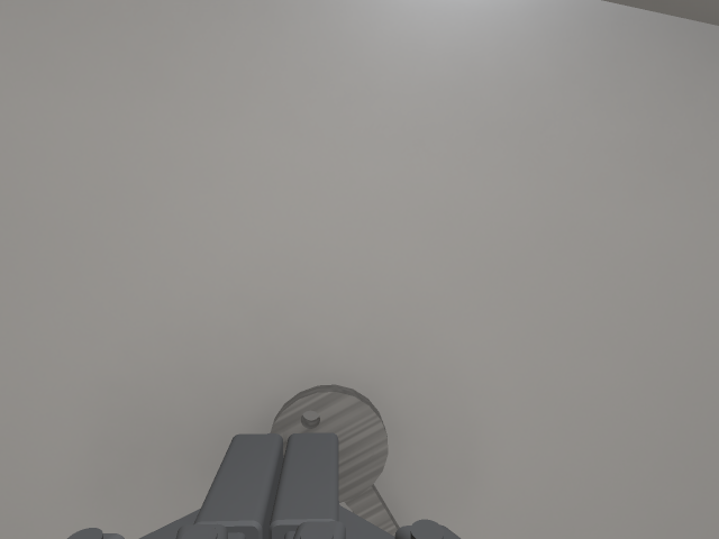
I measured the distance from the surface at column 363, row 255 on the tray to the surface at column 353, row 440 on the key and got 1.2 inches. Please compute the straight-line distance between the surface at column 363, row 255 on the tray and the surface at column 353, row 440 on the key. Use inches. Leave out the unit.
1.2
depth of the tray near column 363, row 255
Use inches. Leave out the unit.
2.8
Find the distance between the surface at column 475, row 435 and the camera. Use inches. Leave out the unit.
3.1
